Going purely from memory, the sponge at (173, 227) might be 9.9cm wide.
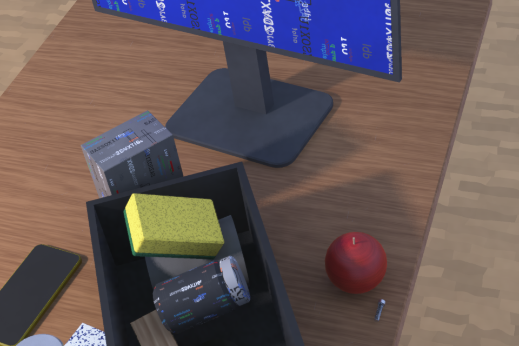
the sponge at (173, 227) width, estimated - 7.2cm
